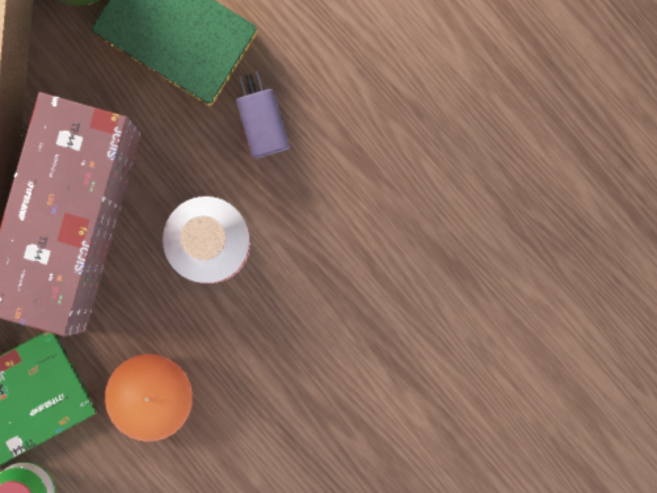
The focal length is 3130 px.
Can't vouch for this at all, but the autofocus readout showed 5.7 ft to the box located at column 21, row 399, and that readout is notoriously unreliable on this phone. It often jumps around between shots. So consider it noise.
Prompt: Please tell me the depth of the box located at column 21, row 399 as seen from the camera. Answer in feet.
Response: 7.5 ft

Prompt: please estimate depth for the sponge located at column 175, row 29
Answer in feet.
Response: 7.5 ft

